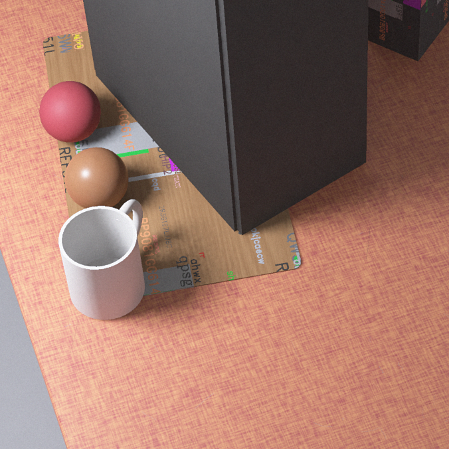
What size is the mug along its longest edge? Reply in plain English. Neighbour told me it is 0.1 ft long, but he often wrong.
The longest visible dimension of the mug is 0.4 ft.

